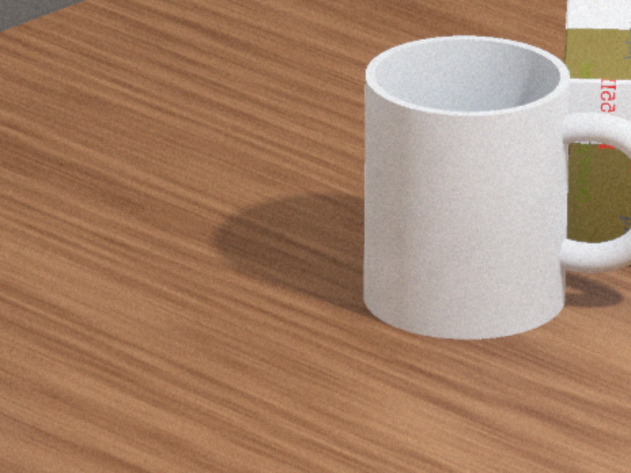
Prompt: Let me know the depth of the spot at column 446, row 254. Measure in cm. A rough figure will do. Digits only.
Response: 245

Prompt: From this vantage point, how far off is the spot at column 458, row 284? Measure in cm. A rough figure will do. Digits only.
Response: 245

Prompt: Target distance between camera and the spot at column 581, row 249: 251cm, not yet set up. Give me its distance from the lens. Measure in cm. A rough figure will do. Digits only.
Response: 247

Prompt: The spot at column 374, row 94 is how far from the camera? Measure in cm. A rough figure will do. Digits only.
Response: 245

